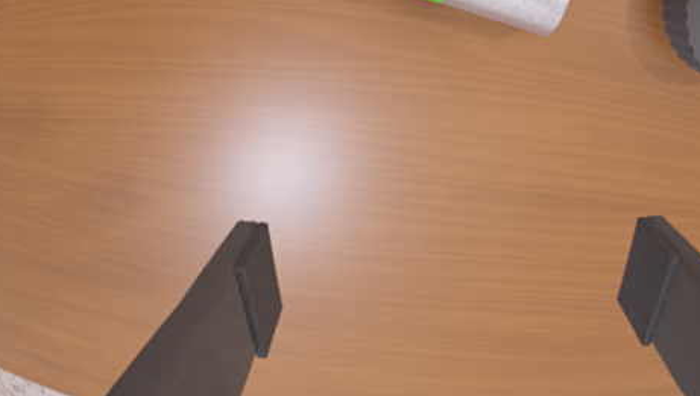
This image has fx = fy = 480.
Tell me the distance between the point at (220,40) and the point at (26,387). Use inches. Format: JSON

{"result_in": 100.3}

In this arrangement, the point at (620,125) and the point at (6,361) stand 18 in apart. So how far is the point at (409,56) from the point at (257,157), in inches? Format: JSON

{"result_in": 2.9}

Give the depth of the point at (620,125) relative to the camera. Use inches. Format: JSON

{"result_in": 6.6}

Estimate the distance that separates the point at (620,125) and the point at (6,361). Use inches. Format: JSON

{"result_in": 18}

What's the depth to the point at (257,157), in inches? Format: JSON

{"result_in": 7.7}

